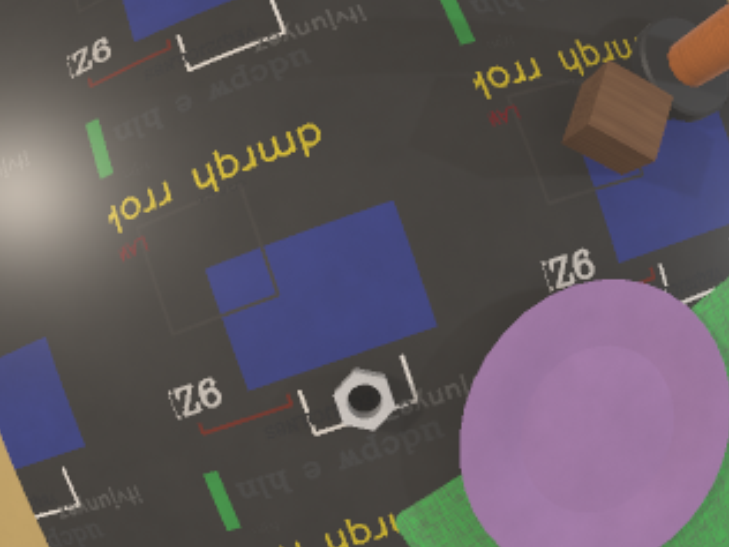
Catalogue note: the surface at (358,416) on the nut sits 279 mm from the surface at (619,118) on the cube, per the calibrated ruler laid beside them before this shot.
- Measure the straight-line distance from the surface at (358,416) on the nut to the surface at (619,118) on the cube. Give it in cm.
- 27.9 cm.
